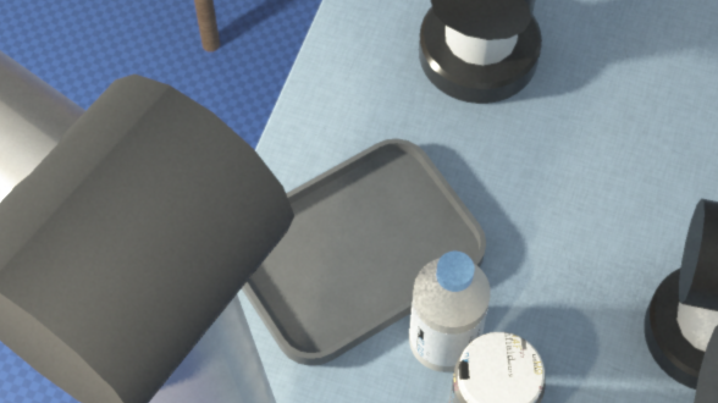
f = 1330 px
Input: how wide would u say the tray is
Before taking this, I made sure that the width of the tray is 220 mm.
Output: It's 220 mm, as stated.
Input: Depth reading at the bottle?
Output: 1093 mm.
